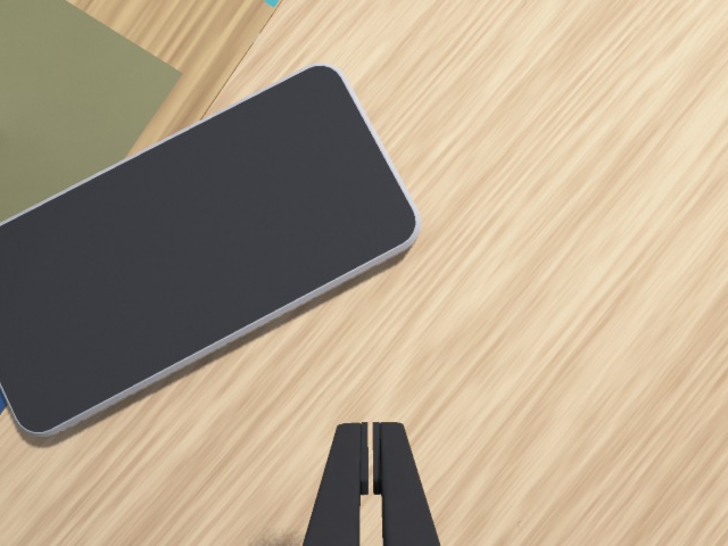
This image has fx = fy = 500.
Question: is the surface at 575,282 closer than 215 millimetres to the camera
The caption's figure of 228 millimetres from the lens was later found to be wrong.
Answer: Yes.

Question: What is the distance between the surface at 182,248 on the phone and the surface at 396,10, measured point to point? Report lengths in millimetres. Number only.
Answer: 118

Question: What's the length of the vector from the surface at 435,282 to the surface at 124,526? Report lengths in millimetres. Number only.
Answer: 138

